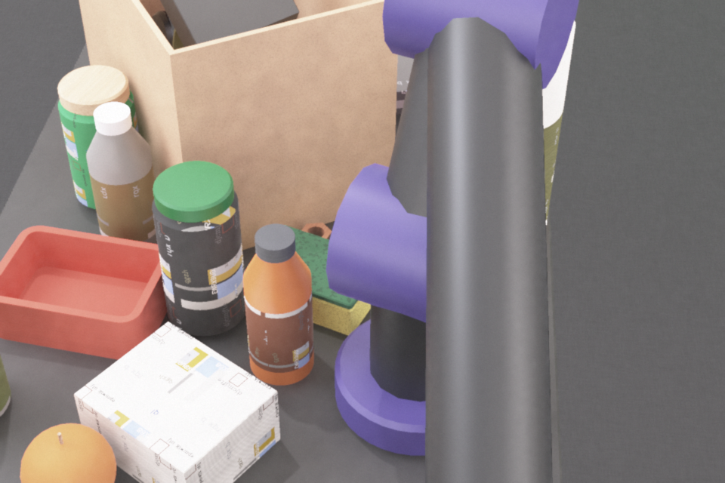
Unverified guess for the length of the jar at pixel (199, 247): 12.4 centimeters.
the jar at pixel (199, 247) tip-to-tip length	14.8 centimeters.
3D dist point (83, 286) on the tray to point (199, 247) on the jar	16.7 centimeters.
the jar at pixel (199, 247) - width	6.5 centimeters.
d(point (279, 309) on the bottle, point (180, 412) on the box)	10.6 centimeters.
